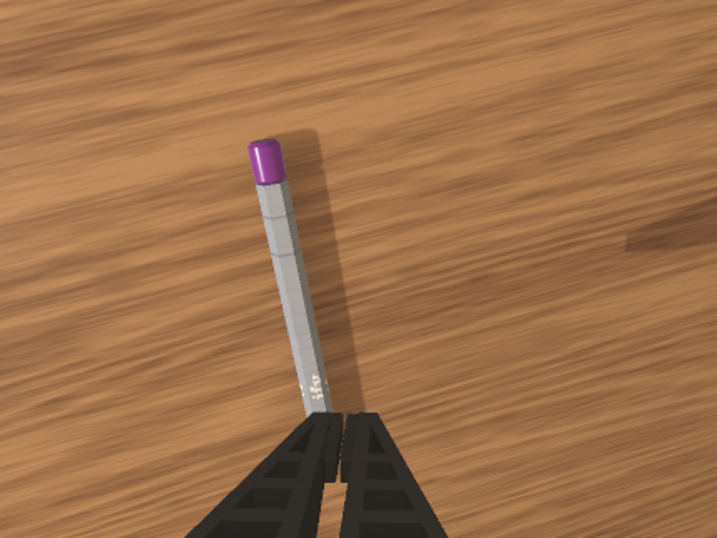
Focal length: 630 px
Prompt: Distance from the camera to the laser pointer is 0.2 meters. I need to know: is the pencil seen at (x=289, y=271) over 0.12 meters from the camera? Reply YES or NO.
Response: YES

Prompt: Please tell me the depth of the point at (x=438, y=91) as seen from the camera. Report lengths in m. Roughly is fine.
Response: 0.17

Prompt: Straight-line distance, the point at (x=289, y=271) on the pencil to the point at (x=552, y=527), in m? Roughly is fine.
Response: 0.15

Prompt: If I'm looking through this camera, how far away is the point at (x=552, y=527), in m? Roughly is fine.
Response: 0.23

